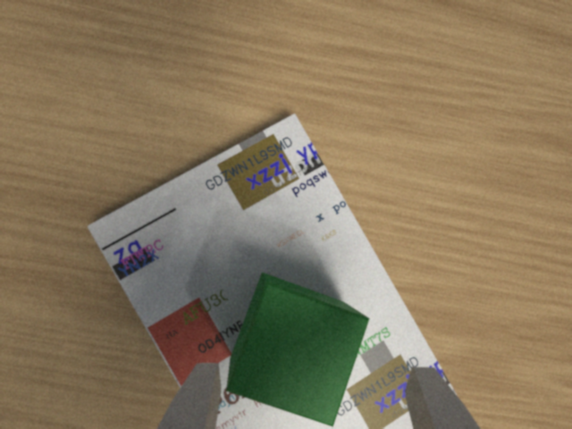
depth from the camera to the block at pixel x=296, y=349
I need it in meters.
0.158 m
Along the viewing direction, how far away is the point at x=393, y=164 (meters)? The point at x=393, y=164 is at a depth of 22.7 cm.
0.227 m
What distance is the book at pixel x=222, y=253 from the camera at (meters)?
0.202 m
